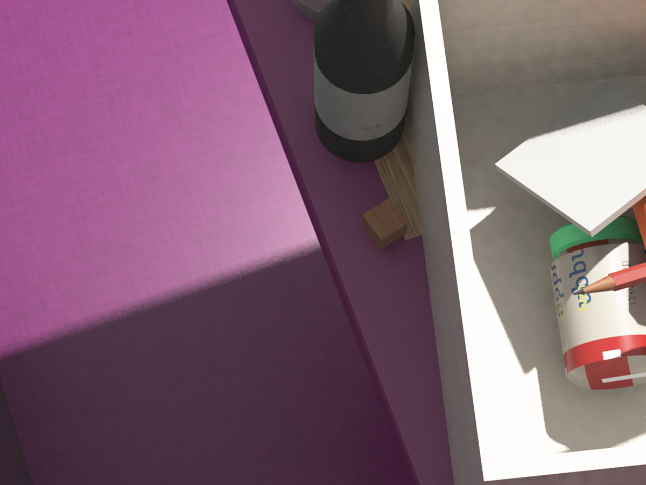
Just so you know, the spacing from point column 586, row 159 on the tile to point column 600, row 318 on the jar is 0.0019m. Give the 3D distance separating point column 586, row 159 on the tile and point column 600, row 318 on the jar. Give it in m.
Roughly 0.098m. The 0.0019m figure must have the wrong number or unit.
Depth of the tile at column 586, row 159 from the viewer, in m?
1.103m.
